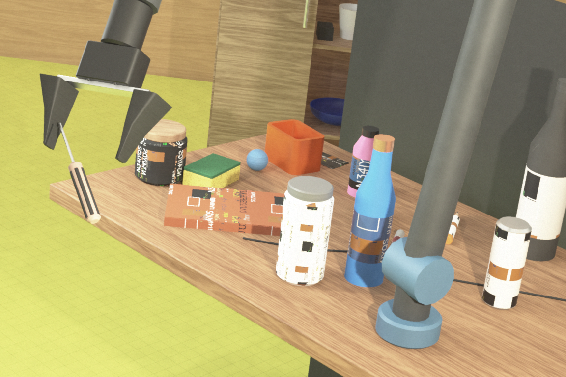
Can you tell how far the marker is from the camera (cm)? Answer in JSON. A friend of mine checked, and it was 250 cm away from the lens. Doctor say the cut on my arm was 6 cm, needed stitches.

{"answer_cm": 250}

